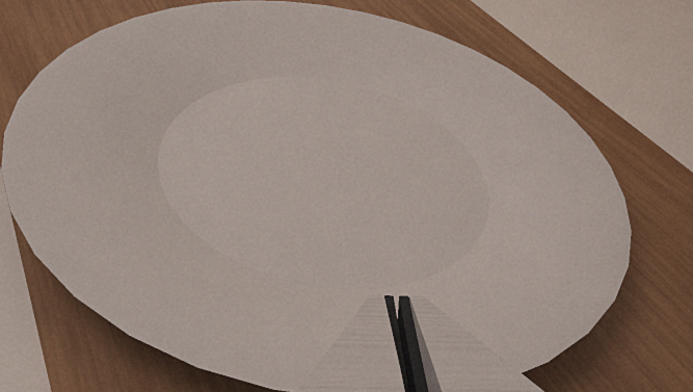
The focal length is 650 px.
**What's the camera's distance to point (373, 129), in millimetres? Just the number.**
265

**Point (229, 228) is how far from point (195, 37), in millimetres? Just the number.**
109

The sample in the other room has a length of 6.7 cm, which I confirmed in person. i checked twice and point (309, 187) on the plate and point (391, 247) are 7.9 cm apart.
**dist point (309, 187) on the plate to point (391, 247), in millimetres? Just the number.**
79

